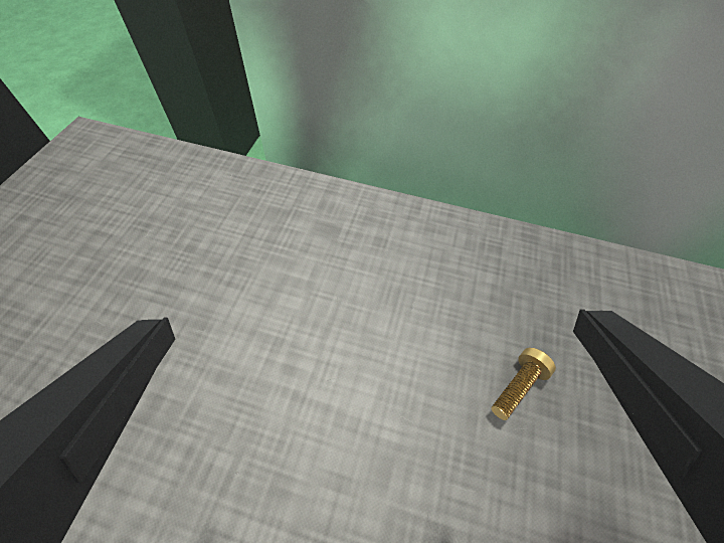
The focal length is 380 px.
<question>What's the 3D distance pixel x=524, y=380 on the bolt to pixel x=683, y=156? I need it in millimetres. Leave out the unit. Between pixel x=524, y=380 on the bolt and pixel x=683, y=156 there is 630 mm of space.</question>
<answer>630</answer>
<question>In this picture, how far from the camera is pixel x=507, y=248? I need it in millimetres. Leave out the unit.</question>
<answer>344</answer>
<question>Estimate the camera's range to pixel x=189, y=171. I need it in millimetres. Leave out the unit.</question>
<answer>384</answer>
